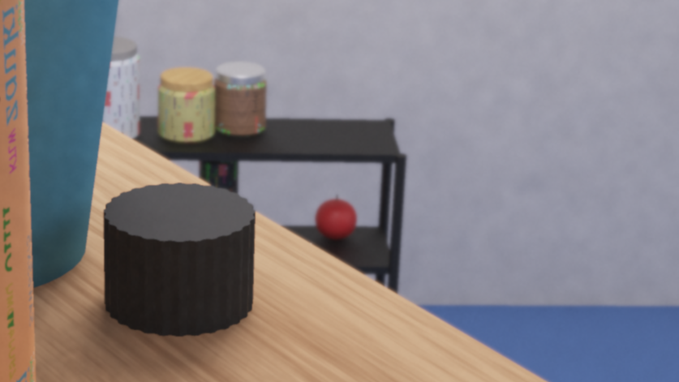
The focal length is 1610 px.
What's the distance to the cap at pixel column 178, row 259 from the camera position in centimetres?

37.9

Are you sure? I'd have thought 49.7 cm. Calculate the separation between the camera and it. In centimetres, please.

37.9

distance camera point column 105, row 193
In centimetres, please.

46.7

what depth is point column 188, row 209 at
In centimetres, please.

39.5

